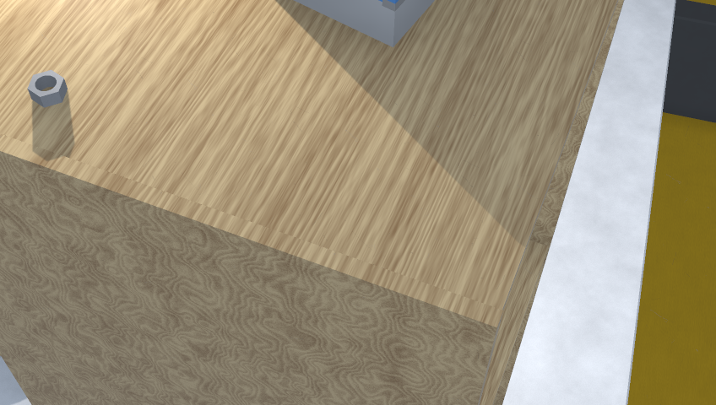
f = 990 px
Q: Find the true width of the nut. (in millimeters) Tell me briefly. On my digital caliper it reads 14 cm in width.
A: Roughly 14mm. The 14 cm figure must have the wrong number or unit.
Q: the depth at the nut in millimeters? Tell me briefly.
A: Somewhere near 403mm.
